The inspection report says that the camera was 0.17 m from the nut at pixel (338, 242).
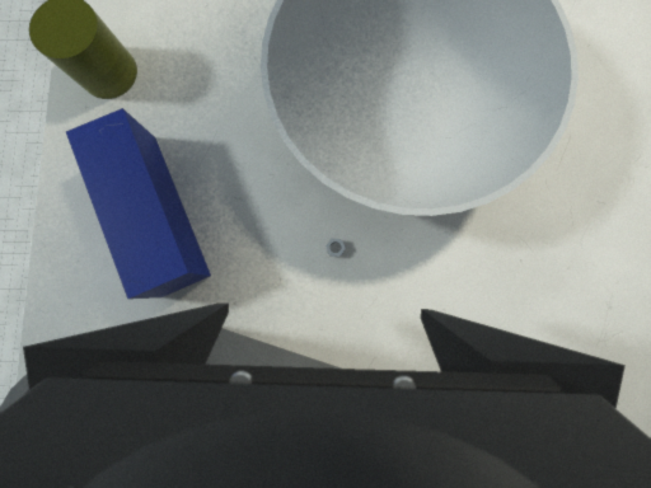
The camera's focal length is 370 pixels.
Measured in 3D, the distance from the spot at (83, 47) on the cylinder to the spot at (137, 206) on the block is 0.07 m.
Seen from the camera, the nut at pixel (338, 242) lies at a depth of 0.17 m.
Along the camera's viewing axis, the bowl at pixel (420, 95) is 0.18 m out.
